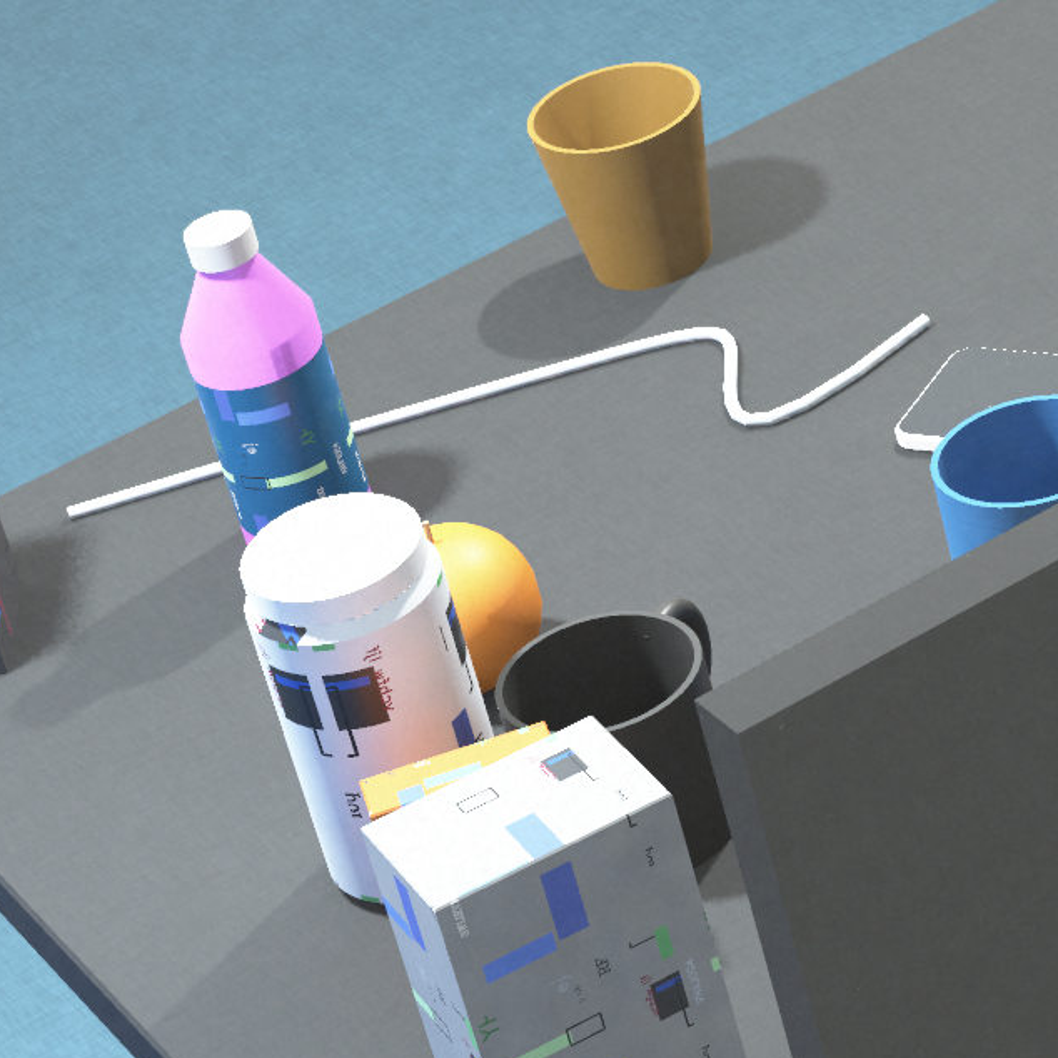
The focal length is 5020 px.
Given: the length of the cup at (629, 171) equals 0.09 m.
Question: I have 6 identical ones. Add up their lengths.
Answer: 0.54 m

